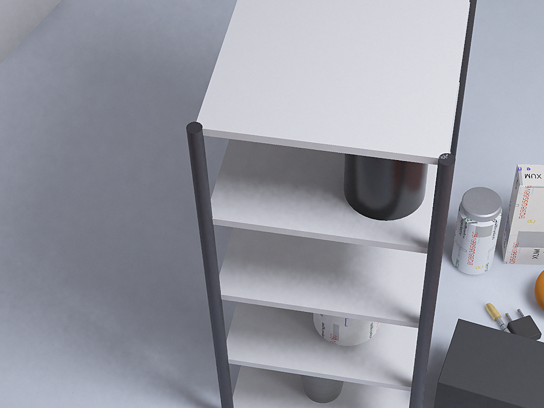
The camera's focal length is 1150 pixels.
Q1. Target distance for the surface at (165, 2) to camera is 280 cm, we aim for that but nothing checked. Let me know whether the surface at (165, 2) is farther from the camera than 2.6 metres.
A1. No

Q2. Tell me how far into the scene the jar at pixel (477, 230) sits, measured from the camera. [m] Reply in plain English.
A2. Estimated at 1.6 metres.

